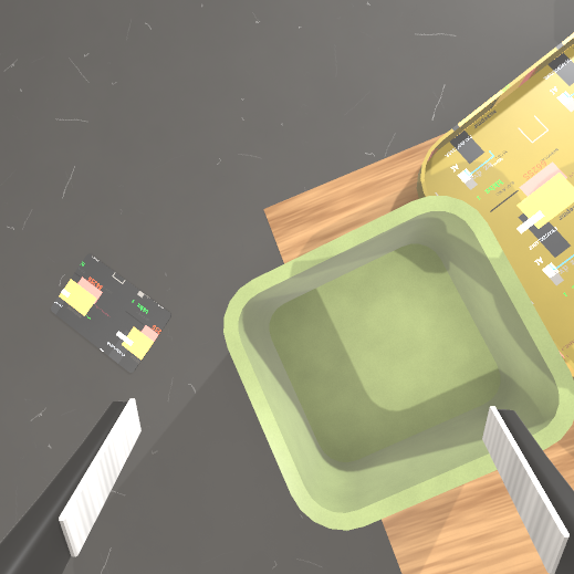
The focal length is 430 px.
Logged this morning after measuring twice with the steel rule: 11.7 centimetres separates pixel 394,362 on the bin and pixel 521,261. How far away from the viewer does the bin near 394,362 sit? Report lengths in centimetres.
31.4 centimetres
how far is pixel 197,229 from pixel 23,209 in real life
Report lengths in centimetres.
16.1 centimetres
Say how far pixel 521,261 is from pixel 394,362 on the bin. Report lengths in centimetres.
11.7 centimetres
